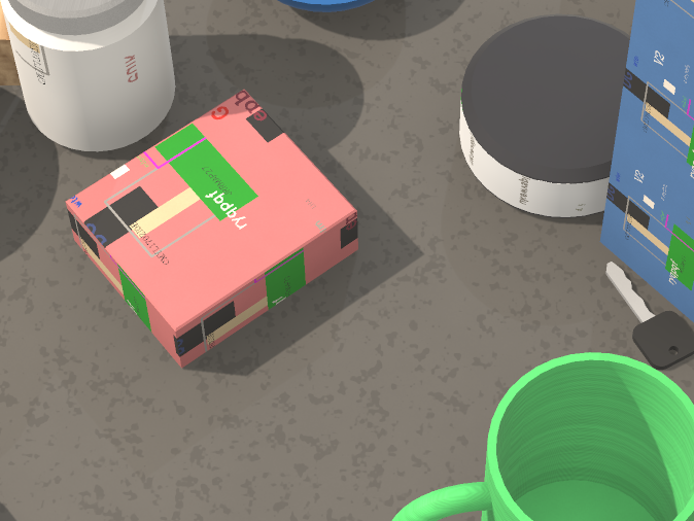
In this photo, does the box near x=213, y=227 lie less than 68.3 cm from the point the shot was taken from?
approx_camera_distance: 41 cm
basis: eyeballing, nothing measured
No
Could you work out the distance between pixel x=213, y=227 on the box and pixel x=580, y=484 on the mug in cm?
Straight line: 17.6 cm.
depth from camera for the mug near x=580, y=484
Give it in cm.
Maybe 85.3 cm.
